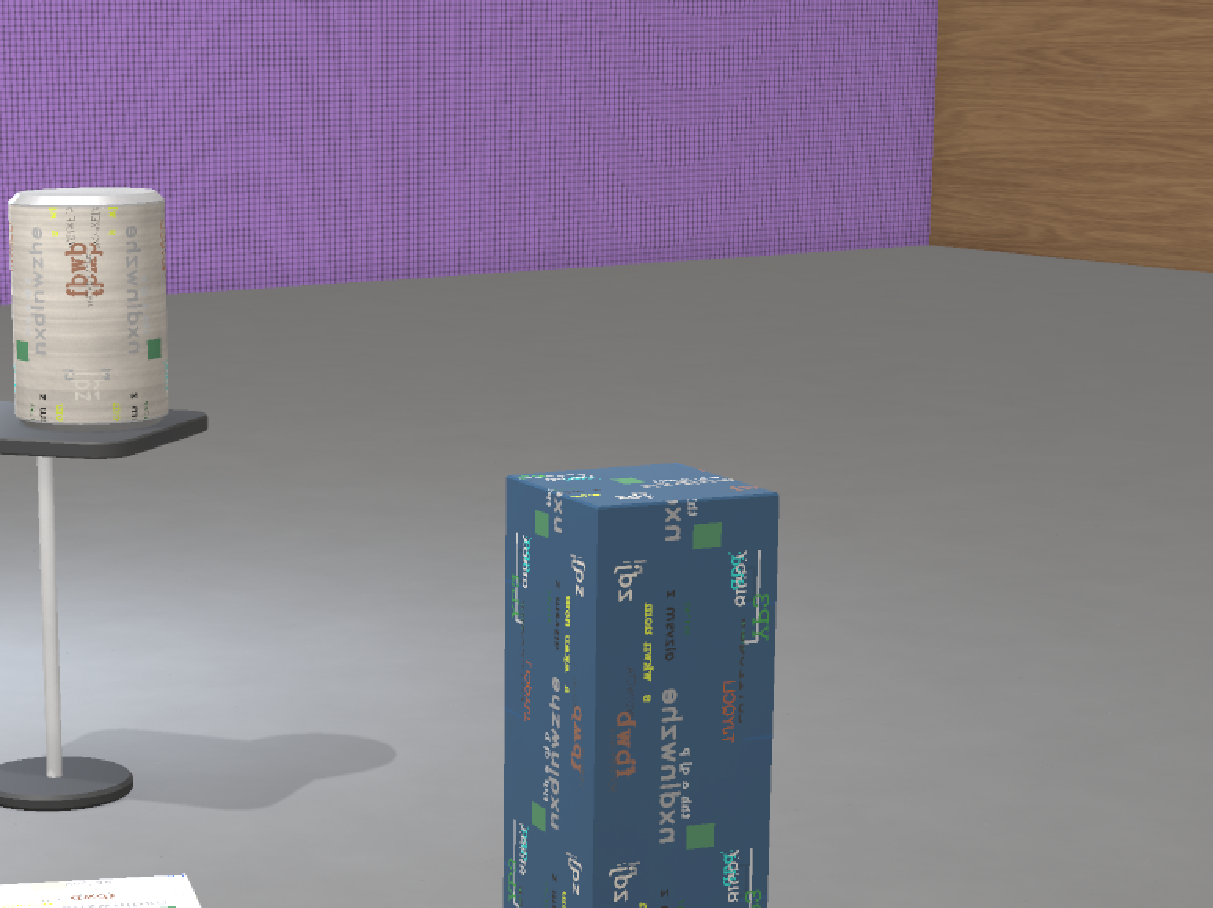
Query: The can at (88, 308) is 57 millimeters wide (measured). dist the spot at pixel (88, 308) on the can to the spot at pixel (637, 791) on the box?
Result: Approximately 375 millimeters
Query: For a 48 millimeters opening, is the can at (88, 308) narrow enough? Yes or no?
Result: No
